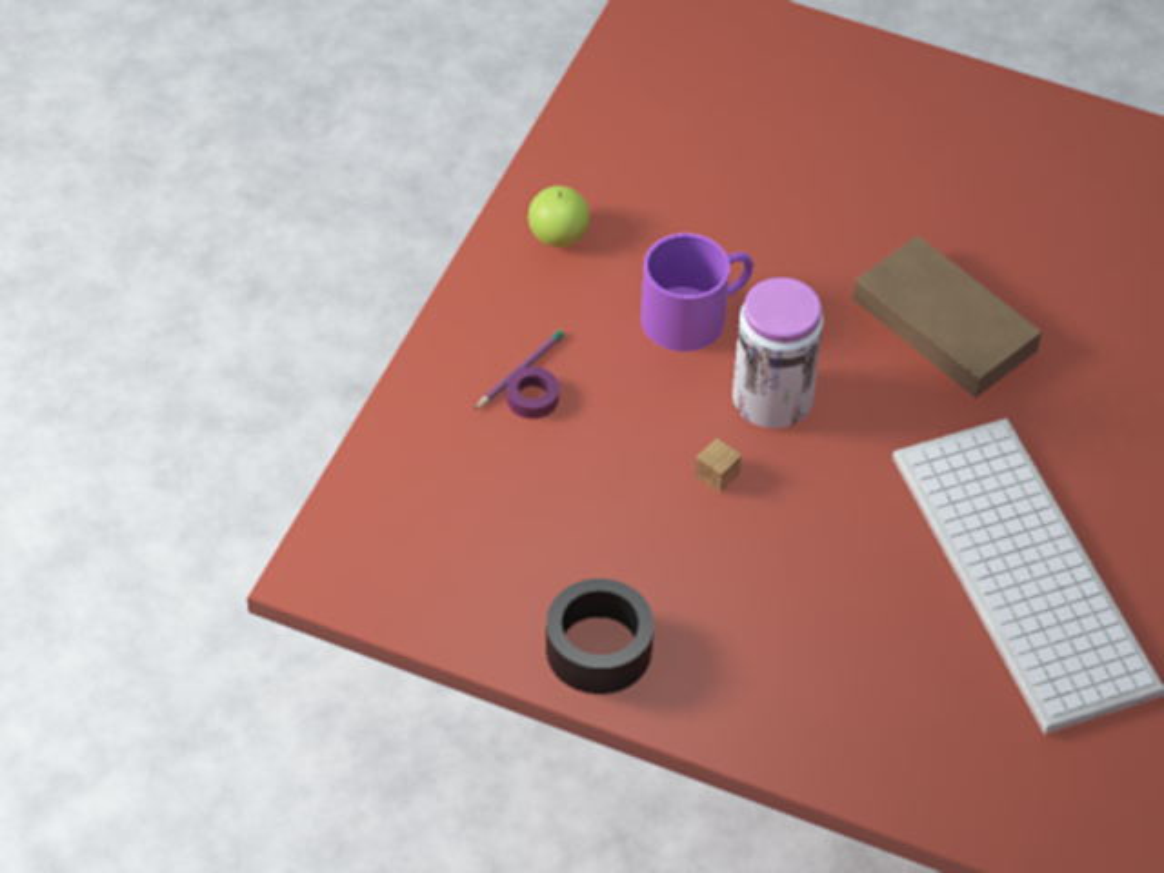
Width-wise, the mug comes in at 0.09m.
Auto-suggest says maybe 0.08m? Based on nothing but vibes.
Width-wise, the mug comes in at 0.09m.
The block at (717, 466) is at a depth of 3m.
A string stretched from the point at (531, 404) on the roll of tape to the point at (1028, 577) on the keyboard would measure 0.54m.
